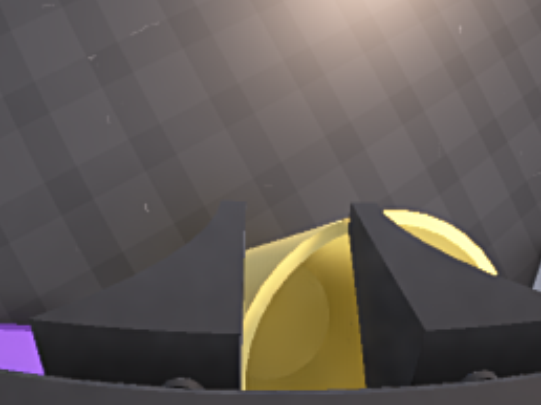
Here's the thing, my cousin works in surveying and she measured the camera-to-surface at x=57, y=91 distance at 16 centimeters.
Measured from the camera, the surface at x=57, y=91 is 16 centimeters away.
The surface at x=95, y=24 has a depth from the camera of 16.4 centimeters.
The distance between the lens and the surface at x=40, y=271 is 15.7 centimeters.
